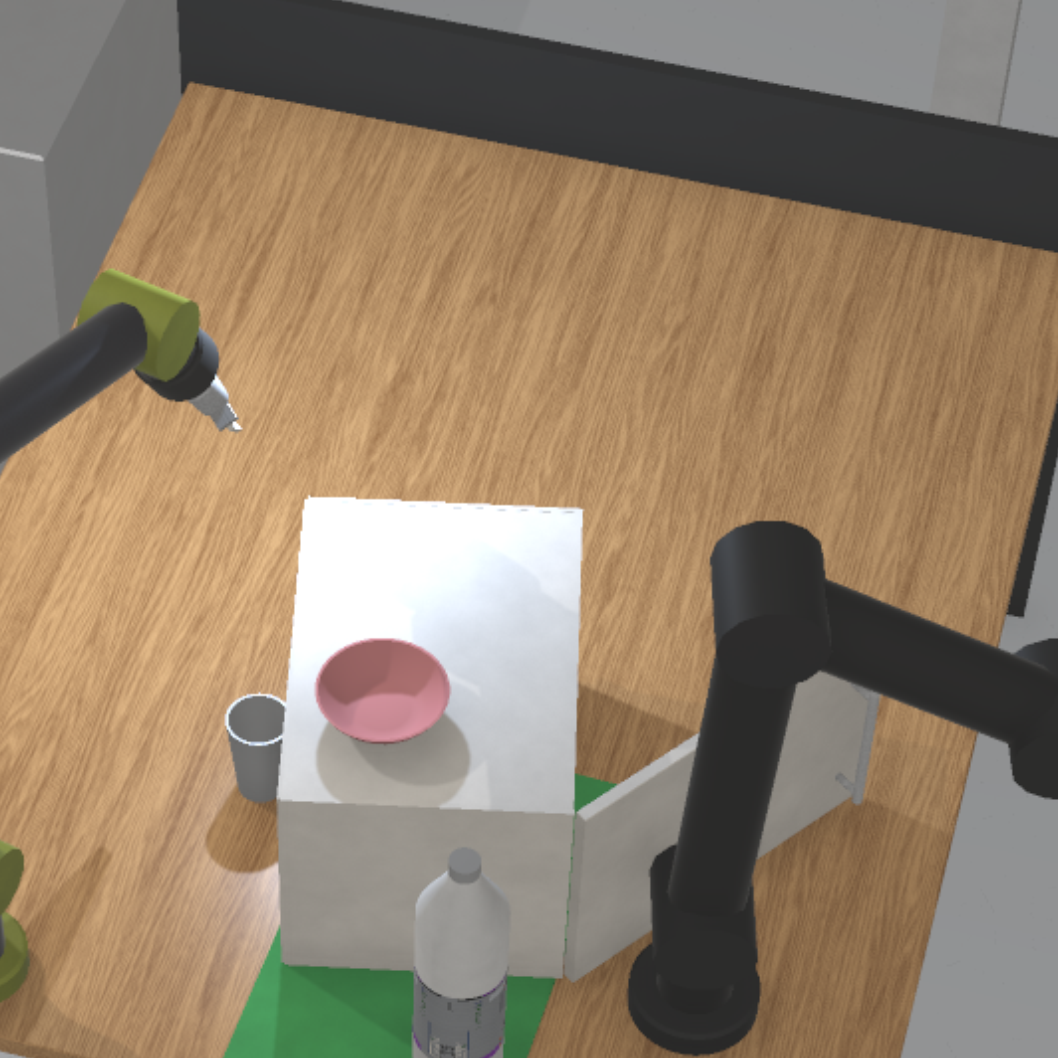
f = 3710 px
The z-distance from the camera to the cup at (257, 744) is 3.71 metres.
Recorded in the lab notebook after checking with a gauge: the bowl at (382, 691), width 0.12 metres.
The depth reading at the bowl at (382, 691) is 3.36 metres.
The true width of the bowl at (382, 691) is 0.12 metres.
